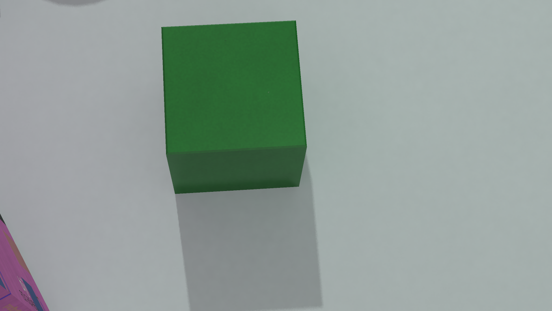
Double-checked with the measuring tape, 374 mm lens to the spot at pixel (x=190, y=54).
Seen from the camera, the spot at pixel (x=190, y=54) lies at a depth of 374 mm.
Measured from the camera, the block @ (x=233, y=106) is 368 mm away.
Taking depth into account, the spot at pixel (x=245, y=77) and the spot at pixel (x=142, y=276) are 96 mm apart.
